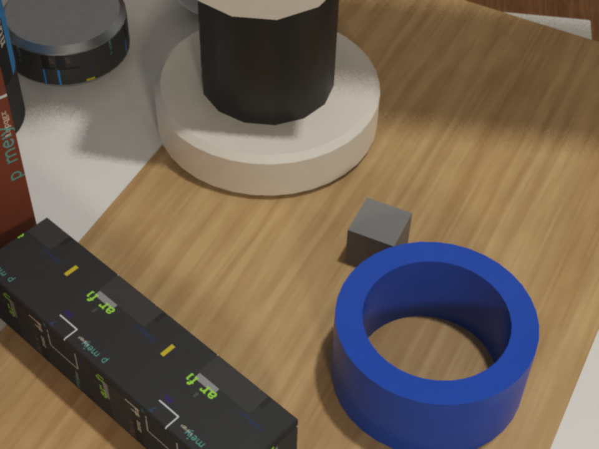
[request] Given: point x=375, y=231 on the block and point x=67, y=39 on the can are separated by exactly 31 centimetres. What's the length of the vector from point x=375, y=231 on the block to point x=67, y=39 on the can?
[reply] 31 centimetres
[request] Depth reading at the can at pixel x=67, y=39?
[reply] around 89.1 centimetres
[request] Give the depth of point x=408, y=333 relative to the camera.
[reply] around 75.4 centimetres
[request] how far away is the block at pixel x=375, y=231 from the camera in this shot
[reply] around 76.9 centimetres
